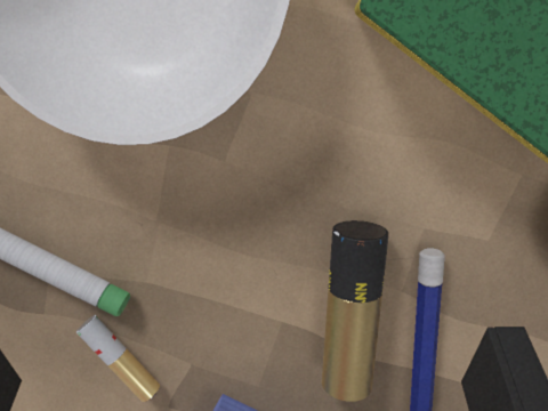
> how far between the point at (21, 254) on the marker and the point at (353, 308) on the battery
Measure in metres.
0.136m
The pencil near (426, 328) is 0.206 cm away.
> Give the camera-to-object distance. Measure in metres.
0.206 cm can't be right. It looks like about 0.206m.
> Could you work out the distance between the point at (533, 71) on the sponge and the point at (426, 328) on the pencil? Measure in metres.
0.107m
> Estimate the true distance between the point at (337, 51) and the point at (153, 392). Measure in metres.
0.164m
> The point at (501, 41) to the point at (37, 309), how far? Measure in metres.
0.213m
